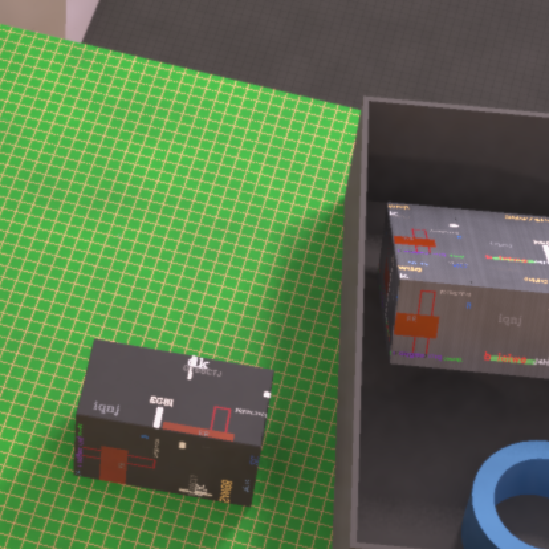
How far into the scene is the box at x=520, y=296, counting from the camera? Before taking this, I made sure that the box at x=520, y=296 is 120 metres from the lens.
Roughly 1.55 metres. The 120 metres figure must have the wrong number or unit.
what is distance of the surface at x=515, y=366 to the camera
about 1.57 metres
